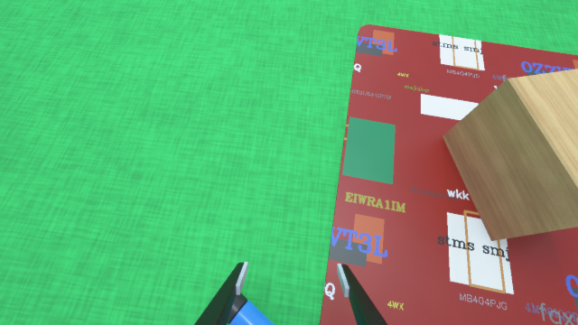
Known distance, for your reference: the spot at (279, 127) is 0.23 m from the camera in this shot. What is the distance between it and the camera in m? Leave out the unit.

0.23

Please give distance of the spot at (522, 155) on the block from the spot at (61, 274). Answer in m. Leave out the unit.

0.31

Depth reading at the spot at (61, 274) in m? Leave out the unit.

0.18

